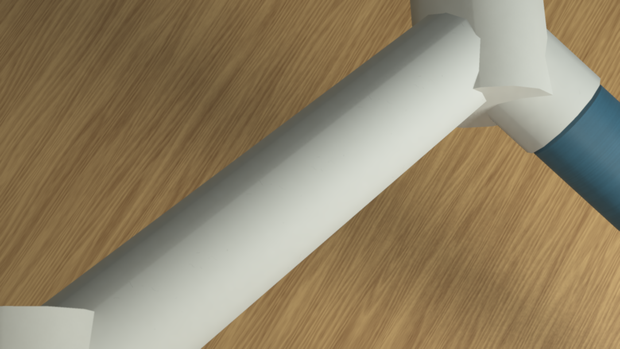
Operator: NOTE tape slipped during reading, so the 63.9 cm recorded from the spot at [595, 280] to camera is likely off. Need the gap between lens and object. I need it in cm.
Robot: 88.9 cm
